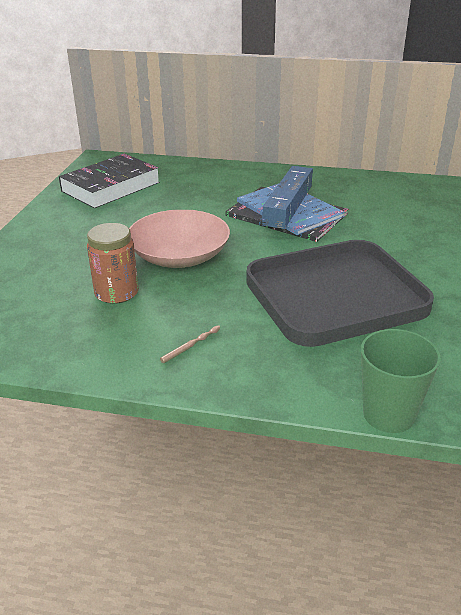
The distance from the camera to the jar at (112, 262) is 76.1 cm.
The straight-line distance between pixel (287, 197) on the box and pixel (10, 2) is 206.1 cm.
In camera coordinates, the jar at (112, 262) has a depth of 76.1 cm.
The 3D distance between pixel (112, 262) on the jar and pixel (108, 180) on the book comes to 32.7 cm.
